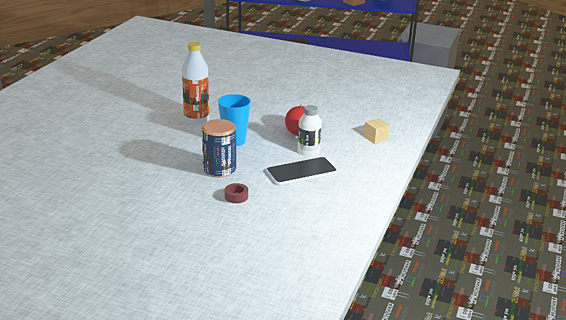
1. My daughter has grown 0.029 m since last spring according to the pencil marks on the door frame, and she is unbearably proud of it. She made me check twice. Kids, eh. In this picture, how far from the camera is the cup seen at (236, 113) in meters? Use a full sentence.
The distance from the camera to the cup seen at (236, 113) is 1.68 m.
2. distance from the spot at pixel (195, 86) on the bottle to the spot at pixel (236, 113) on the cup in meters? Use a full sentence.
The distance from the spot at pixel (195, 86) on the bottle to the spot at pixel (236, 113) on the cup is 0.16 m.
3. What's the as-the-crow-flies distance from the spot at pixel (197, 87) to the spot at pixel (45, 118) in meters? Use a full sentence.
Going straight from the spot at pixel (197, 87) to the spot at pixel (45, 118) covers 0.4 m.
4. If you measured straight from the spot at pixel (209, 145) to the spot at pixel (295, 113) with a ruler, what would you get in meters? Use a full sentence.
Measured point to point, the spot at pixel (209, 145) and the spot at pixel (295, 113) are 0.27 m apart.
